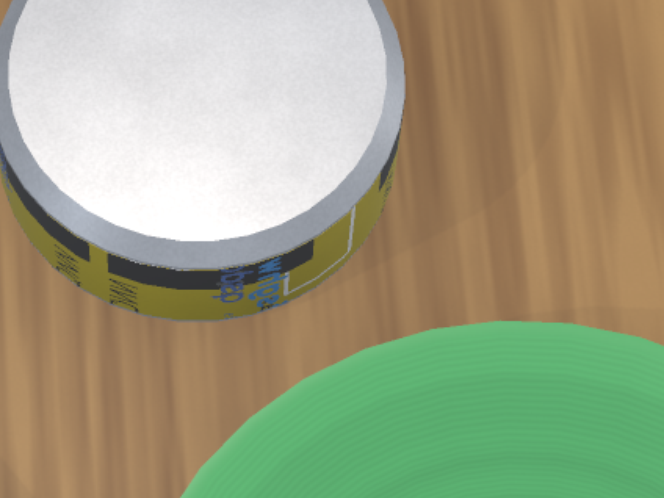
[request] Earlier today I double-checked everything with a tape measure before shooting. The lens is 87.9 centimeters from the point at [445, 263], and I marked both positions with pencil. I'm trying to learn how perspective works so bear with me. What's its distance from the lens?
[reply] 87.9 centimeters
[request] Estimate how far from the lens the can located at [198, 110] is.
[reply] around 84.2 centimeters
